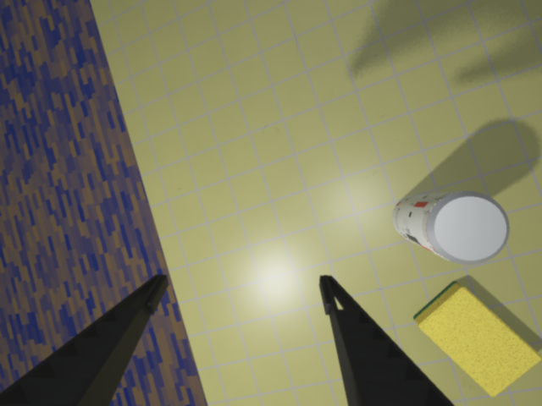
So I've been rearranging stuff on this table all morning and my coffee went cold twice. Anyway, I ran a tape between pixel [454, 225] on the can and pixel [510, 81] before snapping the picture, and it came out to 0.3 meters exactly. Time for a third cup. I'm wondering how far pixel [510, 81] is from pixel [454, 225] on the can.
0.3 meters

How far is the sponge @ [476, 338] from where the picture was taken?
approximately 0.393 meters

